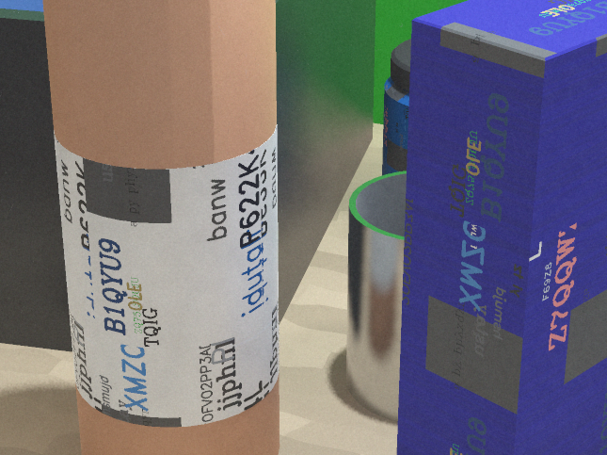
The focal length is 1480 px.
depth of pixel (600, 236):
56 centimeters
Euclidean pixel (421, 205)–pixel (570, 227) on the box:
6 centimeters
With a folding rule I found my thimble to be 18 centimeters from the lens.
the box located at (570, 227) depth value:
54 centimeters
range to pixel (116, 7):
53 centimeters
